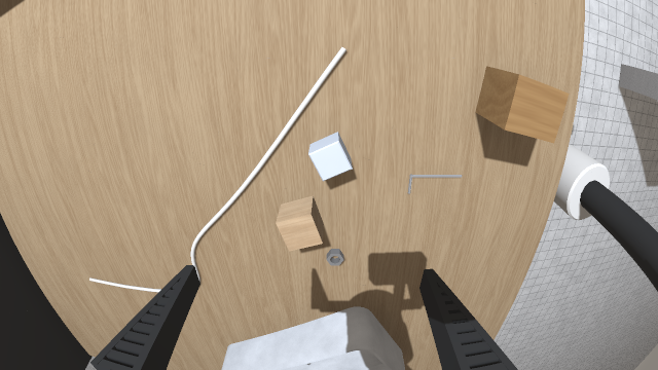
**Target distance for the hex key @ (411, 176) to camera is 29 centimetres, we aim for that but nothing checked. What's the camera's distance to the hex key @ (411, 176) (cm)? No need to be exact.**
33

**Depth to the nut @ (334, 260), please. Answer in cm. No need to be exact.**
39

